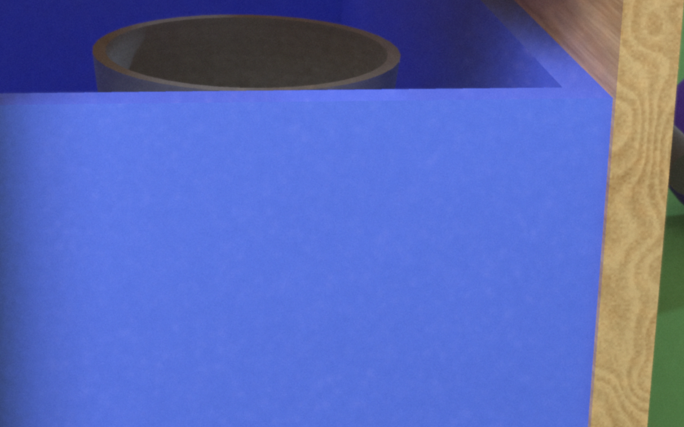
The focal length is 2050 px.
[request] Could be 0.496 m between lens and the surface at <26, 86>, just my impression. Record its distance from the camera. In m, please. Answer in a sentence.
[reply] The camera depth at the surface at <26, 86> is 0.675 m.
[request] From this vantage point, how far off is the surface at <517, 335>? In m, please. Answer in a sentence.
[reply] In camera coordinates, the surface at <517, 335> has a depth of 0.411 m.
